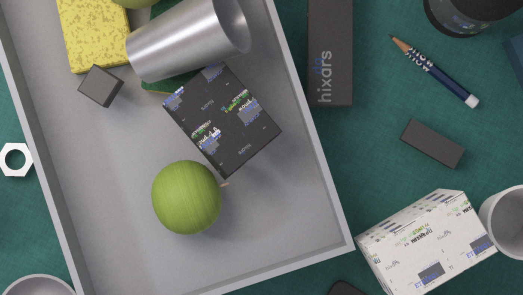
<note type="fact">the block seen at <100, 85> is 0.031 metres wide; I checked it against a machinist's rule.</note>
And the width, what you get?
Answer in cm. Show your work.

Actual size = 3.1 cm (as stated)
No estimate is needed, so the answer is 3.1 cm.
